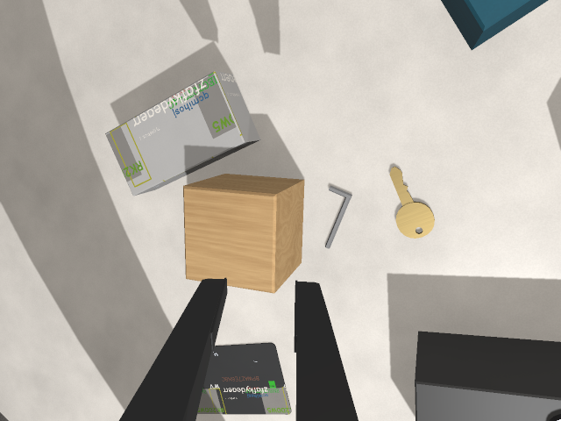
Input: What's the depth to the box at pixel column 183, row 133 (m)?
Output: 0.255 m
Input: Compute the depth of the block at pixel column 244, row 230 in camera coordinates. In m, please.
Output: 0.225 m
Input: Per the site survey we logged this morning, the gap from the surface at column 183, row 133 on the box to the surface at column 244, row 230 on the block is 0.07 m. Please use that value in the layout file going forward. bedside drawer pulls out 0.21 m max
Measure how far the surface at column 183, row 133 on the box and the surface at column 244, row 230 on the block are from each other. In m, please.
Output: 0.07 m
